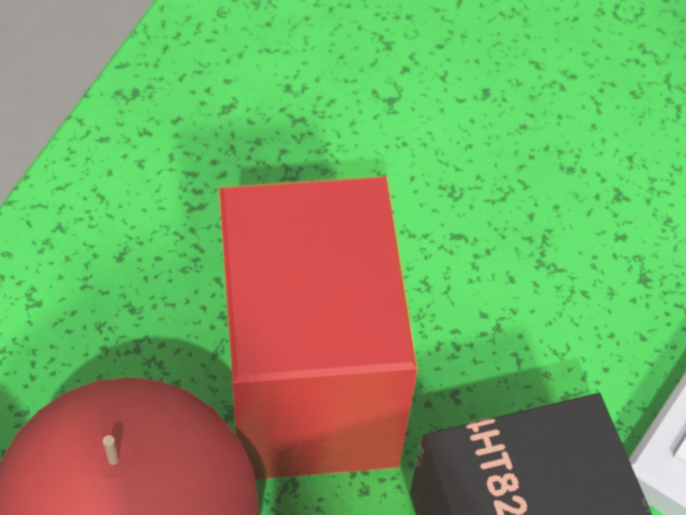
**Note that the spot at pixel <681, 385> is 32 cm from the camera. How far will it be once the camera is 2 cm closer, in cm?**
30 cm

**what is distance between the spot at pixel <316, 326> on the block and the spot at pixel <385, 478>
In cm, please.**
6 cm

